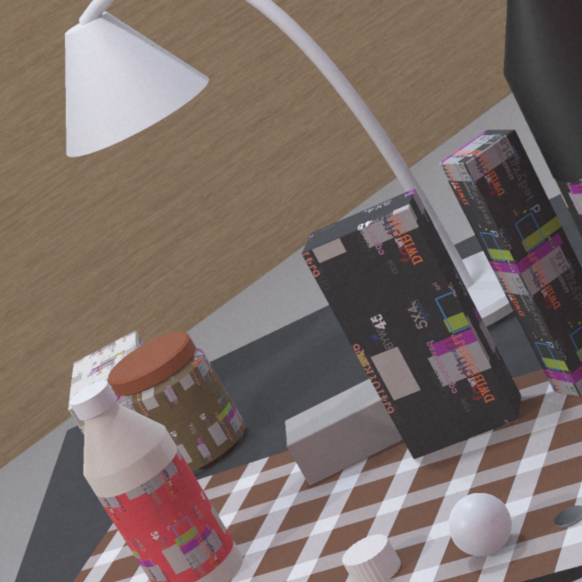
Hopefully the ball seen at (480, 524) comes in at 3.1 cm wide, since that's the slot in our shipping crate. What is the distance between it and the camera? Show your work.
True span ~ 3.9 cm
Edge pixels: (448, 524), (511, 524)
Apparent span = 511 - 448 = 63 px
Focal length ~ 1830 px
Depth = focal length * true span / apparent span = 1830 * 3.9 / 63 = 113.3 cm
